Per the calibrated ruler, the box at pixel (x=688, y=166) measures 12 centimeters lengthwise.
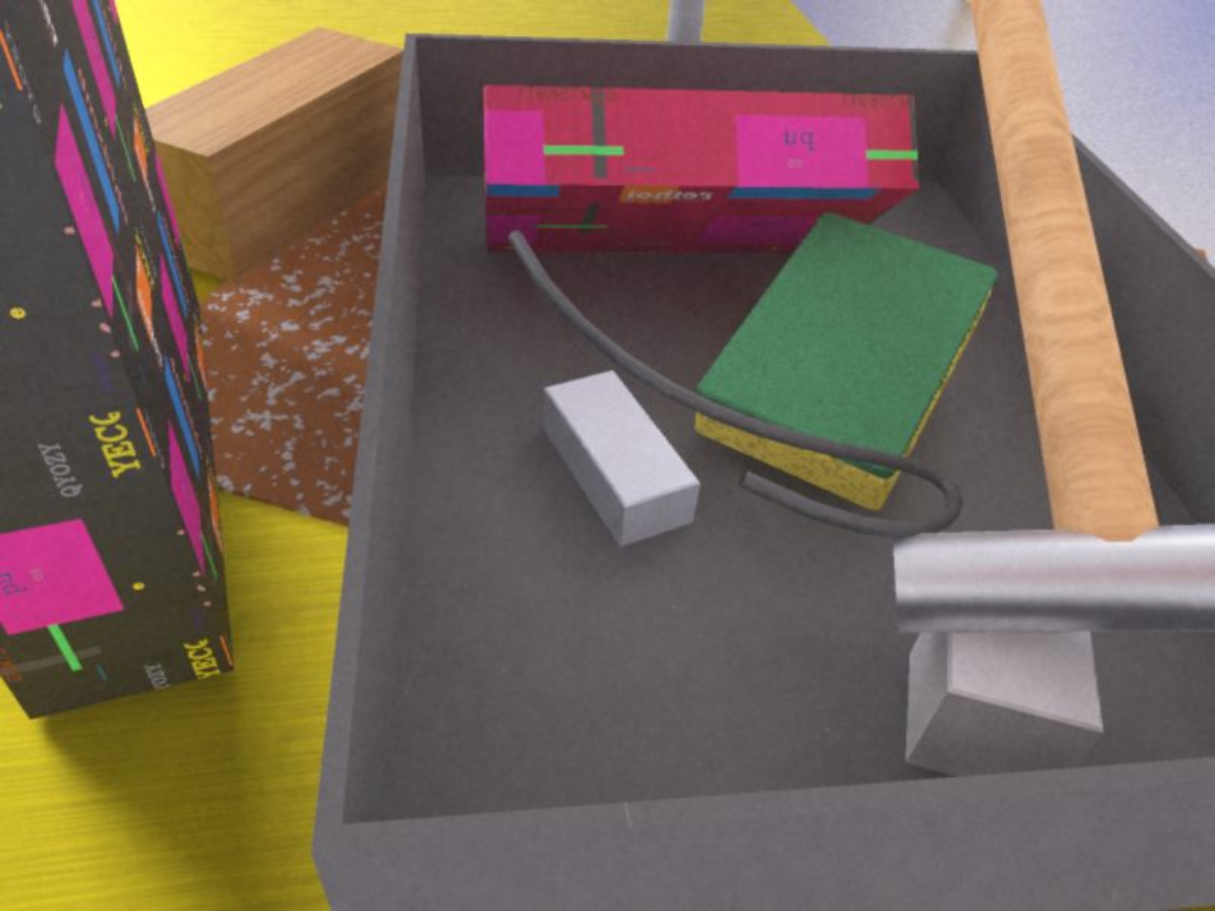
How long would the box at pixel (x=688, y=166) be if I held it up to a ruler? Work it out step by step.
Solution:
True size = 12.0 cm, as given
There's nothing to calculate: the length is 12.0 cm.
